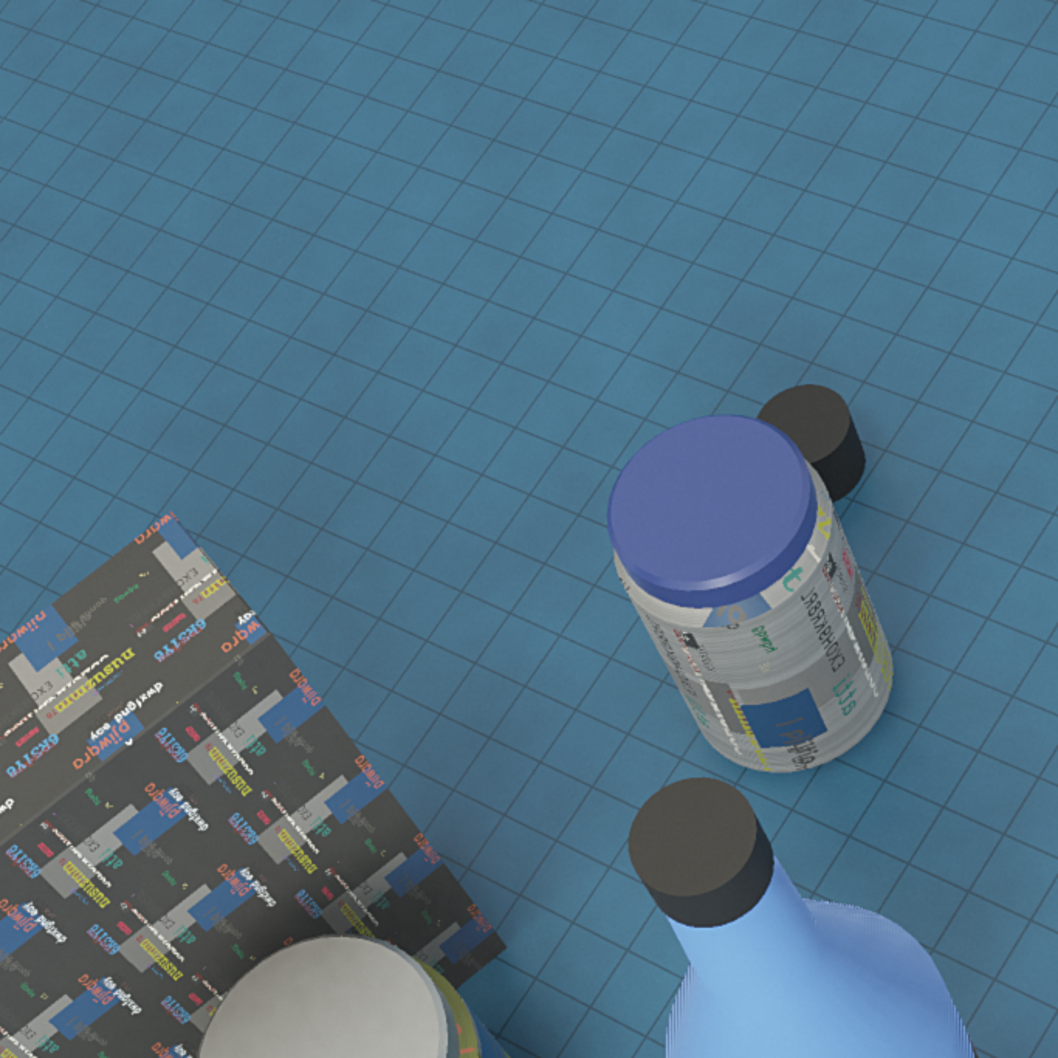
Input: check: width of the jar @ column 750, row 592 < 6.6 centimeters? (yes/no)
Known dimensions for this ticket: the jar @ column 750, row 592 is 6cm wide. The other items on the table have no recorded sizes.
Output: yes
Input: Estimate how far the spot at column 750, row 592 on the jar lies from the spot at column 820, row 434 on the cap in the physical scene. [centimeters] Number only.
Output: 12.7
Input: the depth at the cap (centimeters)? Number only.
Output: 86.6
